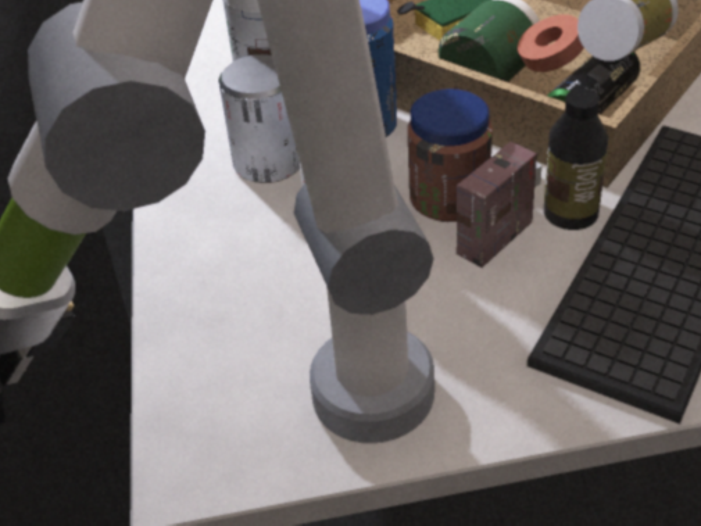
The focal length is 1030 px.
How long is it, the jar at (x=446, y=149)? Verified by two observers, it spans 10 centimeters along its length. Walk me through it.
Actual span ≈ 10.0 cm (given)
No estimate is needed, so the answer is 10.0 cm.
